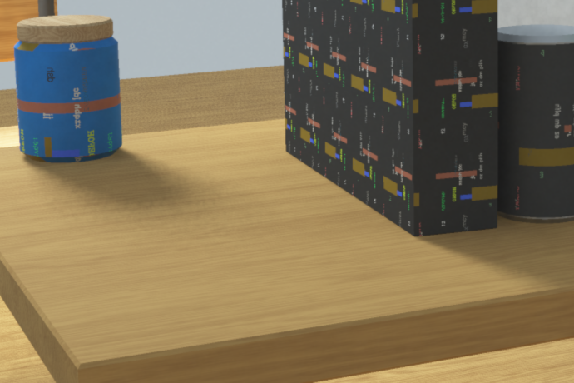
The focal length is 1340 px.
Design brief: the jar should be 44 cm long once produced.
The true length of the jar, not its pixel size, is 12.2 cm.
